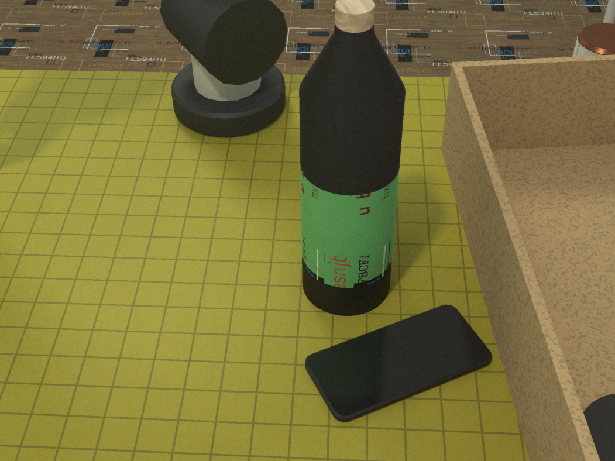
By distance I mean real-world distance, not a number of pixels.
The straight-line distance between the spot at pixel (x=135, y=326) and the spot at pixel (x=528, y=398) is 37.1 cm.
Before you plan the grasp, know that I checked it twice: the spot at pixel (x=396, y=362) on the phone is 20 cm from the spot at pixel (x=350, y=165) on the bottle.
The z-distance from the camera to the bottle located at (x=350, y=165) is 75.1 cm.
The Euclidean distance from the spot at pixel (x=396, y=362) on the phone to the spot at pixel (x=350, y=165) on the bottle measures 20 cm.
